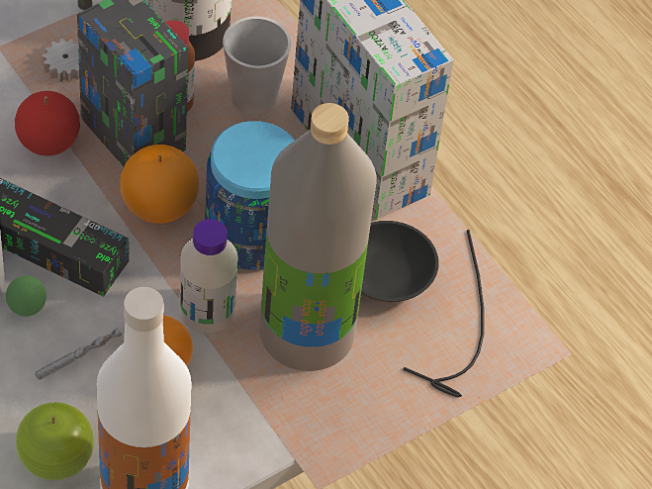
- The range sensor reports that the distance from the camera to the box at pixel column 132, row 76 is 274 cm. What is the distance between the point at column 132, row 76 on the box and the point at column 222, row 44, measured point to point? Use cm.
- I get 33 cm.
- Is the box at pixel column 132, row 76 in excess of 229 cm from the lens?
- Yes
